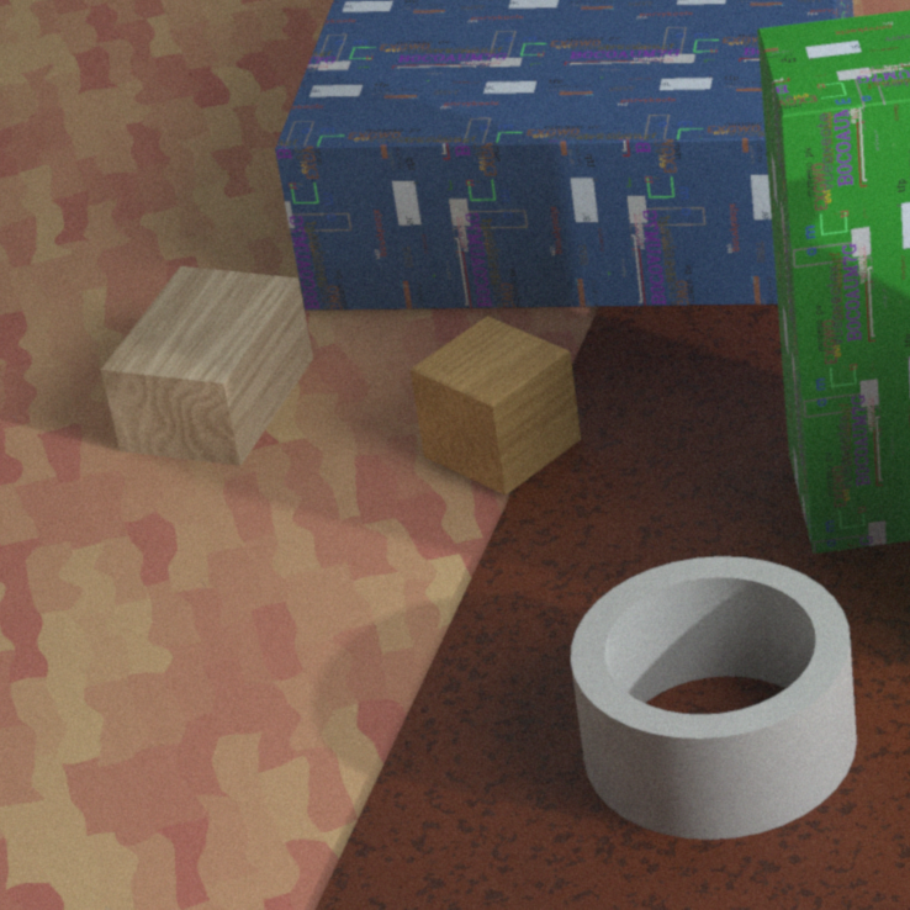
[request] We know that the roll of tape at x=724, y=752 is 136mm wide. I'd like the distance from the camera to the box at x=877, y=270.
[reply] 1565mm
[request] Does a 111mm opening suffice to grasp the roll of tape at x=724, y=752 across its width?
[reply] no
